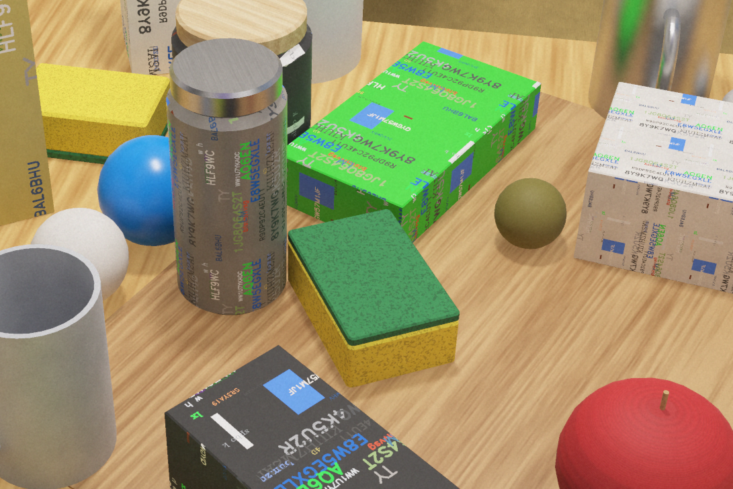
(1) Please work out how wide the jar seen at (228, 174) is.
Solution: It's about 6.2 centimetres across.
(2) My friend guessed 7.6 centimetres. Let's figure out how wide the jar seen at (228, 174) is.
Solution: roughly 6.2 centimetres
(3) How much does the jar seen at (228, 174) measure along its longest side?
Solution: close to 15.7 centimetres
